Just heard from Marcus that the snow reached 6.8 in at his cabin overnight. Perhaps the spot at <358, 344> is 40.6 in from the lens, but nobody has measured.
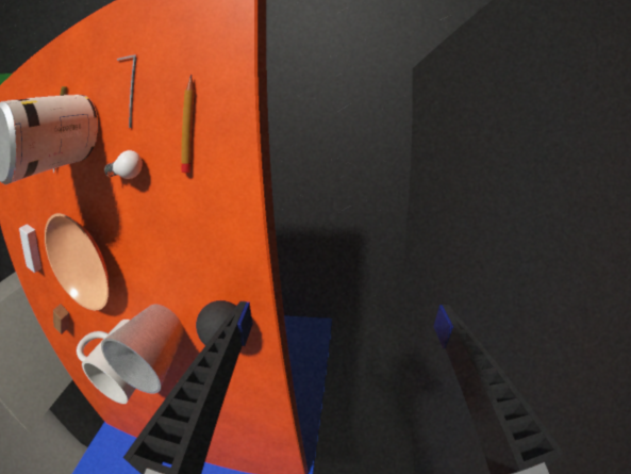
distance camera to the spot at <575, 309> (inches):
5.7
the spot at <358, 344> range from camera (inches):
42
